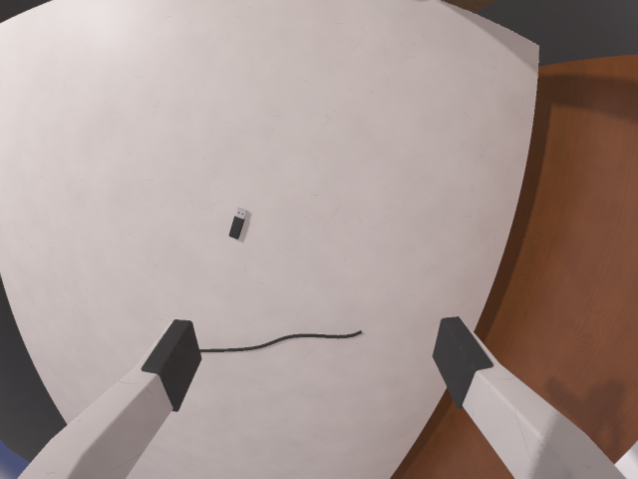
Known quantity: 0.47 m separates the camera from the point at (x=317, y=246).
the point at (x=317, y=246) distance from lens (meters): 0.47
